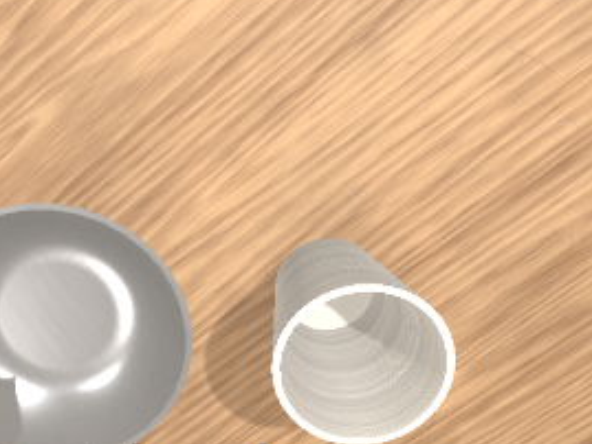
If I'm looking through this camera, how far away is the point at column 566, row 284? 16.6 inches
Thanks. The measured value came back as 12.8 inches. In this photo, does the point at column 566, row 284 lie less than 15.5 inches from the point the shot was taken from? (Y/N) Y
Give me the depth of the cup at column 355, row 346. 11.9 inches
